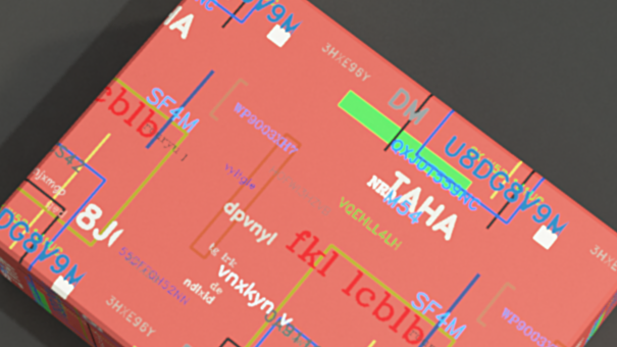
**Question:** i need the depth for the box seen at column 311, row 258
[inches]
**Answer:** 15.6 inches

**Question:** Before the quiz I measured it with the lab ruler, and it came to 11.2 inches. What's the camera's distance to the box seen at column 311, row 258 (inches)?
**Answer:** 11.2 inches

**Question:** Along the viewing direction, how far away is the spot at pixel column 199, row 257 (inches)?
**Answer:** 11.2 inches

